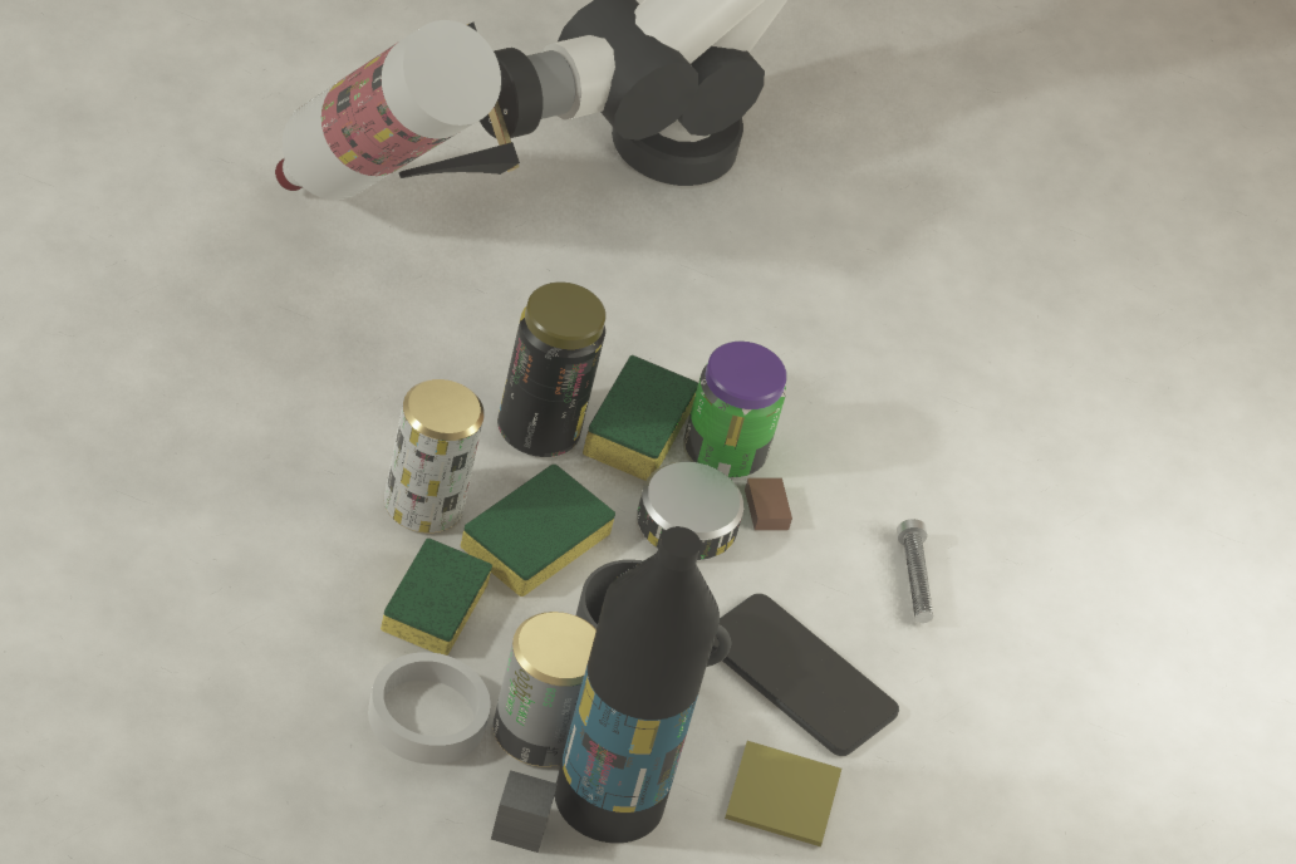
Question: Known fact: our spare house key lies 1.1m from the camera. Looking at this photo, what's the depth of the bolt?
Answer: Roughly 3.88m from the viewpoint.

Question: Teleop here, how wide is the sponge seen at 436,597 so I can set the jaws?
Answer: Probably around 0.06m.

